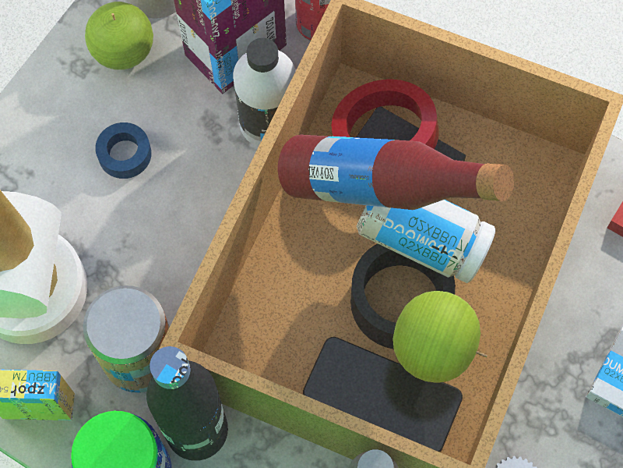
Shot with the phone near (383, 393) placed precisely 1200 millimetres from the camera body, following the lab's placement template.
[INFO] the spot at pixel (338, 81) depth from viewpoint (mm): 1337
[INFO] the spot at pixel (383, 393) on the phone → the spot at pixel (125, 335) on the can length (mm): 262
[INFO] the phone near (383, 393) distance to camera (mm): 1200
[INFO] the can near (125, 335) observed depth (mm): 1118
